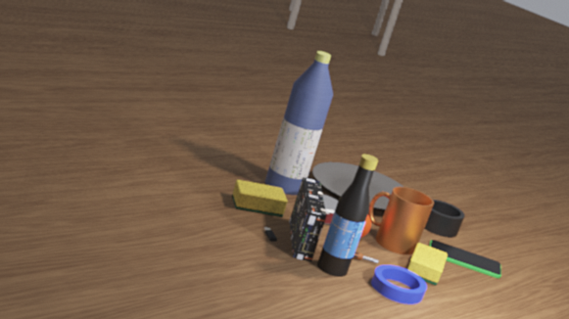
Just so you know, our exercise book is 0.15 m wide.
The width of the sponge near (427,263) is 0.06 m.
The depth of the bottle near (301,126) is 1.89 m.
